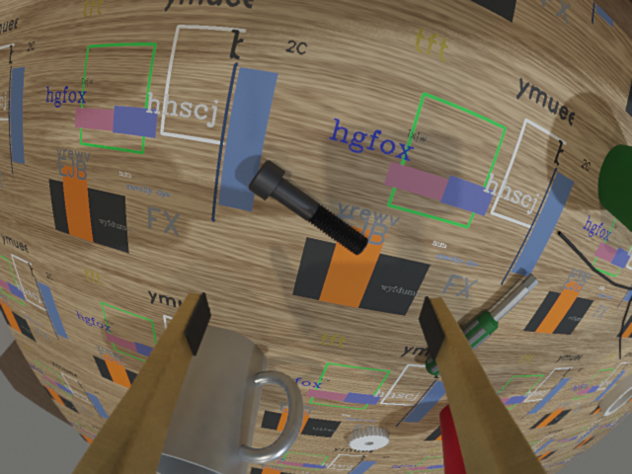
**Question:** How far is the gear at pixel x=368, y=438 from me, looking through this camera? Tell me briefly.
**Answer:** 27.1 cm or so.

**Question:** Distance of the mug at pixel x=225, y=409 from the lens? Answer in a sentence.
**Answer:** The camera is 15.6 cm from the mug at pixel x=225, y=409.

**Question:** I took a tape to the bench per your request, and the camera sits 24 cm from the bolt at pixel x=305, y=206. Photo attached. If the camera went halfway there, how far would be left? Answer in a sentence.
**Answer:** It works out to 12 cm.

